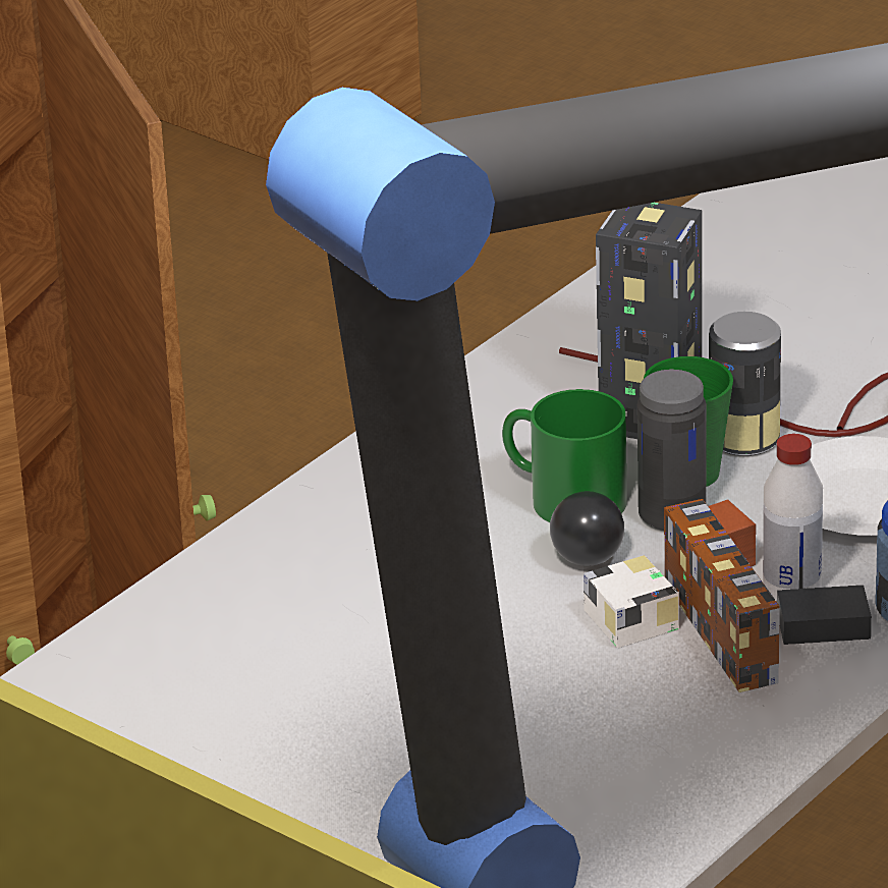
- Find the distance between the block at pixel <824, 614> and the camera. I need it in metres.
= 3.51
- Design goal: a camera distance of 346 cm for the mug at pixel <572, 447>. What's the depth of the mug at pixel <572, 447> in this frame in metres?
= 3.62
